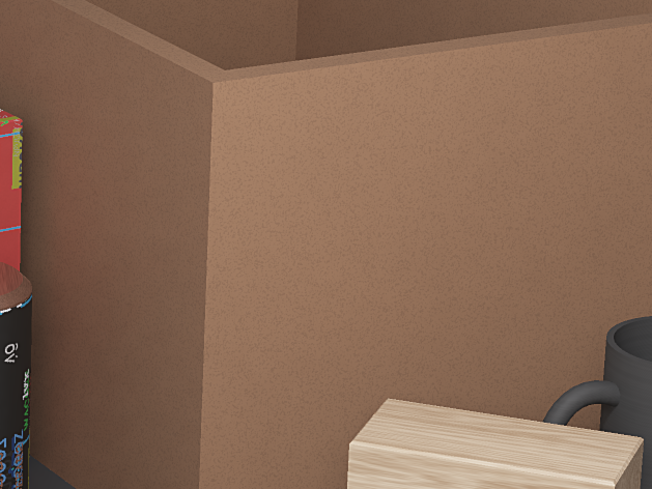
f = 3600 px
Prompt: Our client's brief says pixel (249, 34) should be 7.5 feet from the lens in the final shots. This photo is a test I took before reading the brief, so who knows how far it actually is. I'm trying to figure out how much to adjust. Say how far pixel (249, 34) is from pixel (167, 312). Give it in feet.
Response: 1.4

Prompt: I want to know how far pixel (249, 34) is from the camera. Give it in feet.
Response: 6.4

